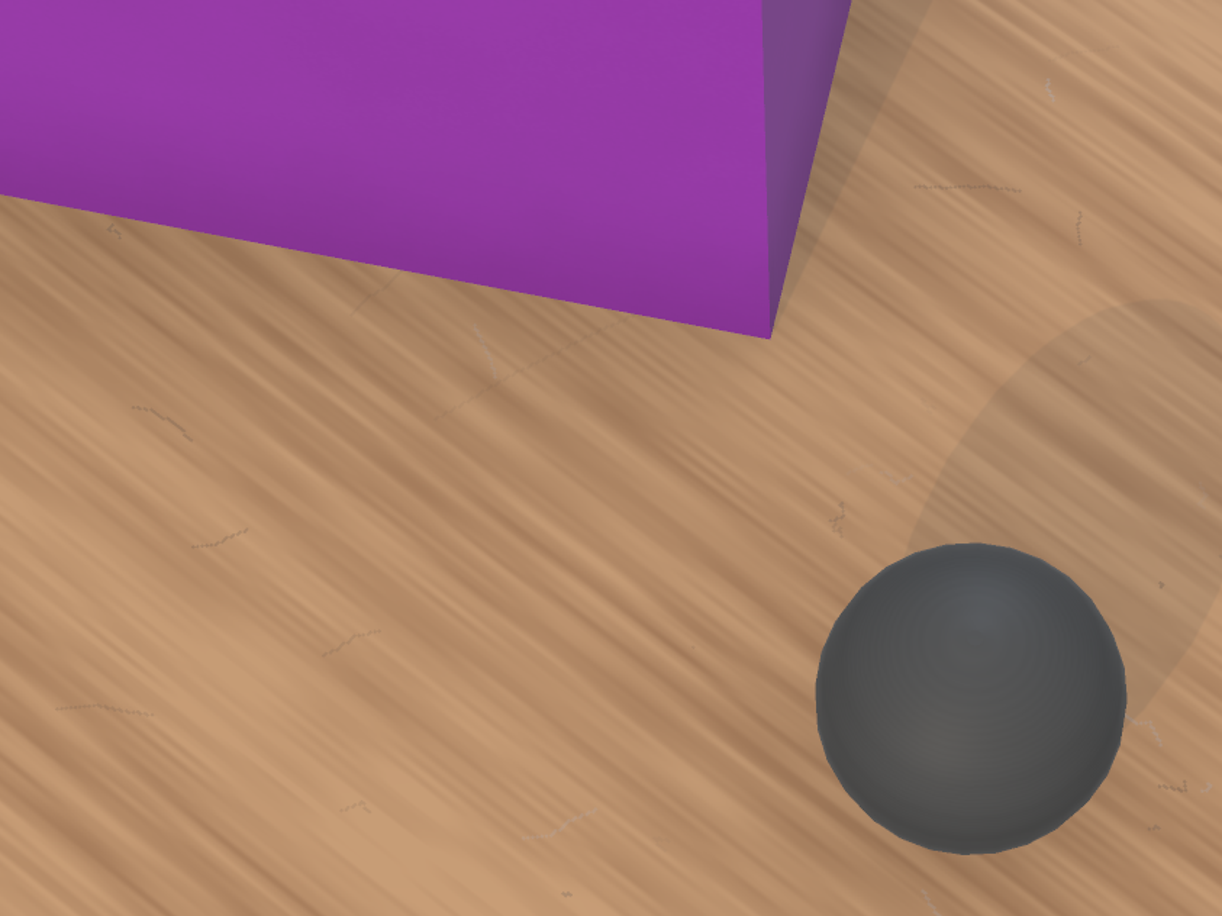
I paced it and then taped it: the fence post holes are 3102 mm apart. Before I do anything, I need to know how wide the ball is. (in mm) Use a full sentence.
The ball measures 39 mm across.

